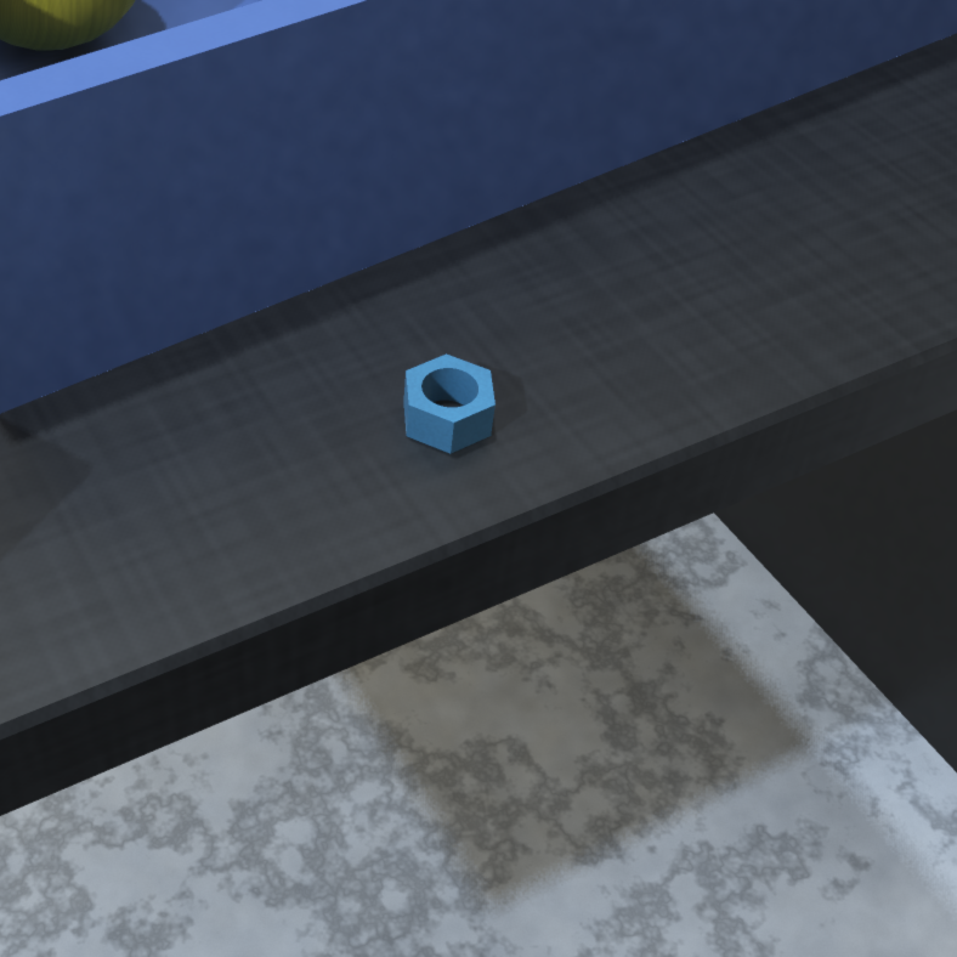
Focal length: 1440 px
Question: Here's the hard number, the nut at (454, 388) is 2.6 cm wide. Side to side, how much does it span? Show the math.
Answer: Real size ~ 2.6 cm, as given
Answer: 2.6 cm
